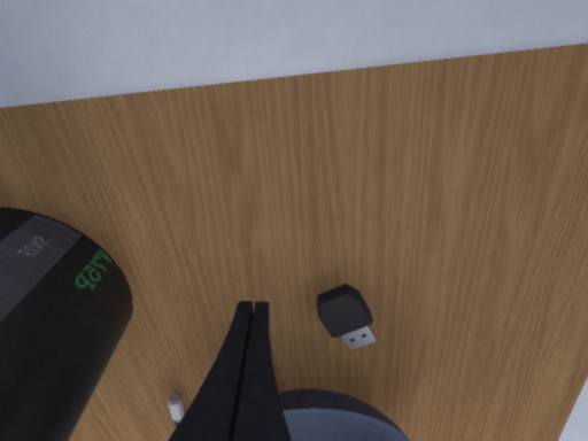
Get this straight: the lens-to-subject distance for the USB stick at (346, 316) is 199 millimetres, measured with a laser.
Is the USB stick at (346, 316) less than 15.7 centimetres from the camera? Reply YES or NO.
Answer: NO
